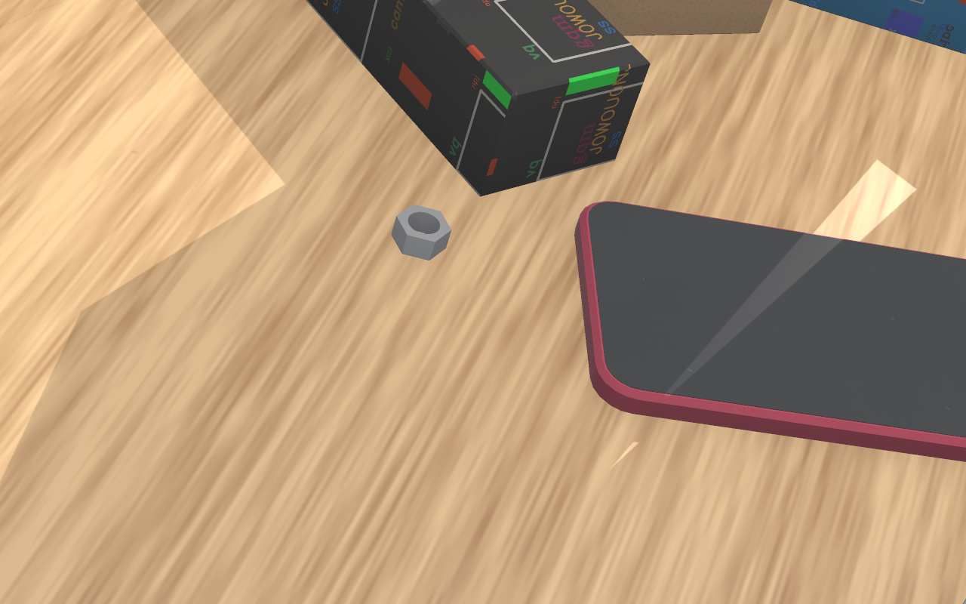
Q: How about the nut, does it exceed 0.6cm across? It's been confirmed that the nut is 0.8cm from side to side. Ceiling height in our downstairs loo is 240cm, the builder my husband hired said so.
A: yep
